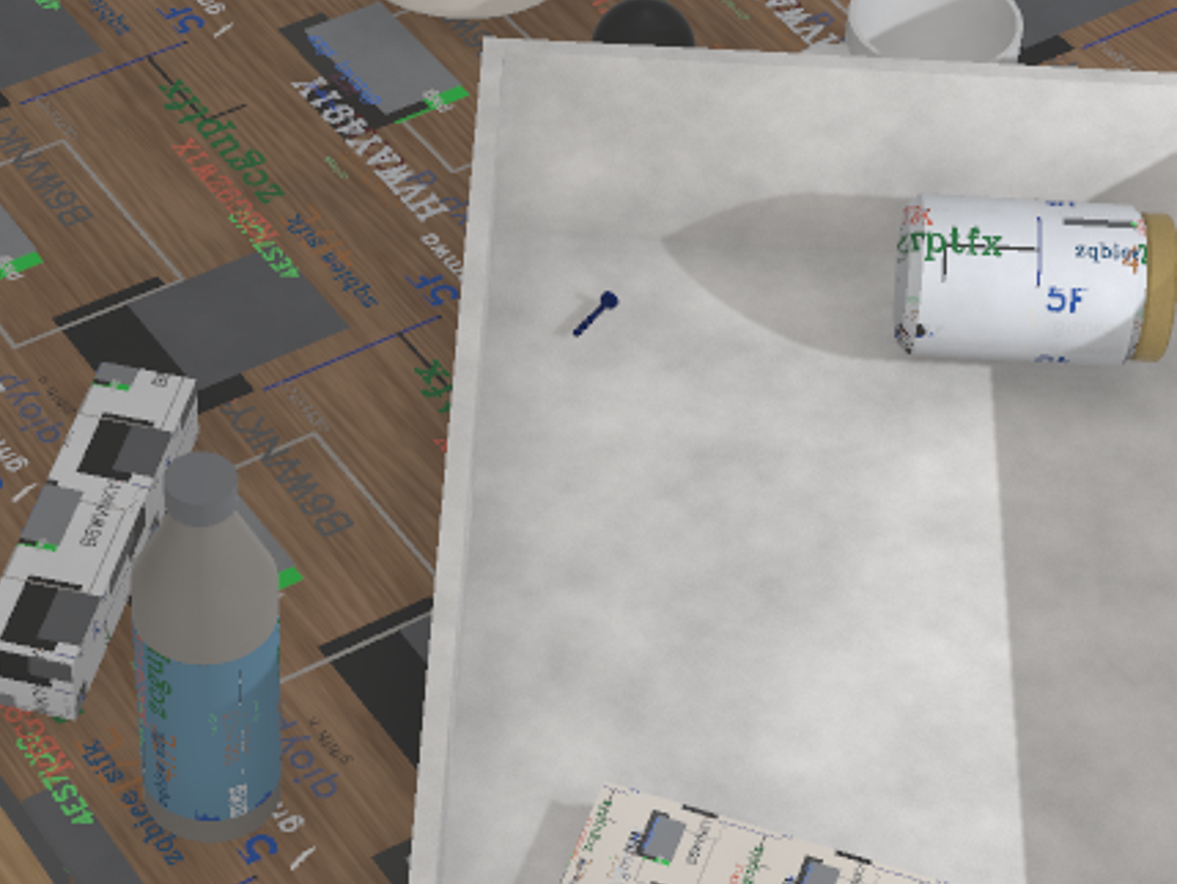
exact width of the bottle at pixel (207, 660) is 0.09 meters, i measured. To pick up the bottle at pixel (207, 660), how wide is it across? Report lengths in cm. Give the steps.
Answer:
True size: about 9.0 cm (your figure)
There's nothing to calculate: the width is 9.0 cm.
